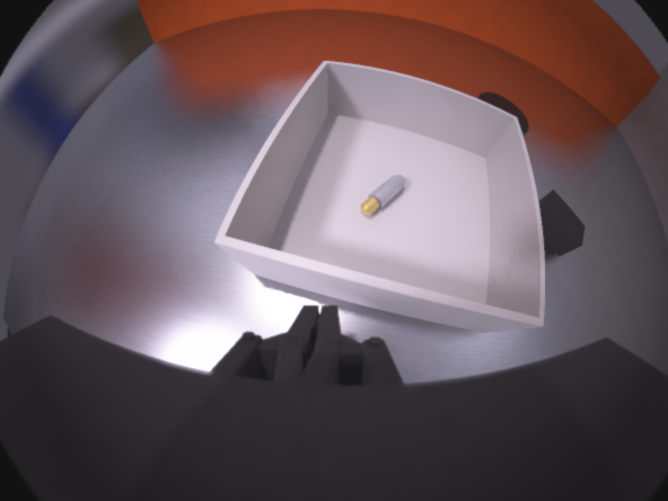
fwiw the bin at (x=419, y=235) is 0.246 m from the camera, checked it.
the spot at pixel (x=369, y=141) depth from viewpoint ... 0.292 m.
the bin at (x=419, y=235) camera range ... 0.246 m.
